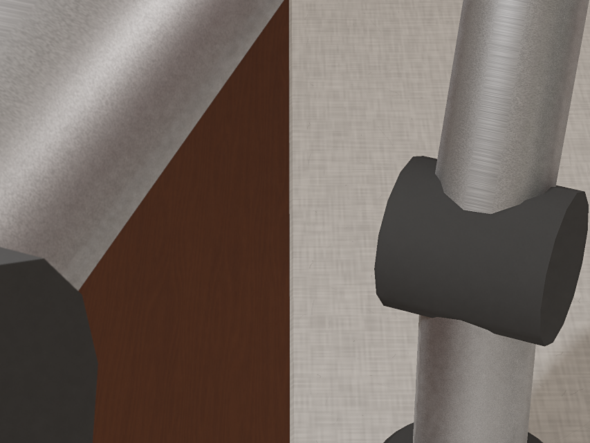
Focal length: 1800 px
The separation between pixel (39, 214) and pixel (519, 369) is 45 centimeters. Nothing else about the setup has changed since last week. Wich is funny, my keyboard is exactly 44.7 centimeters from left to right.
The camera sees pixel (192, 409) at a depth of 178.9 centimeters.
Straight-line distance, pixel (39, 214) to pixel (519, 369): 45 centimeters.
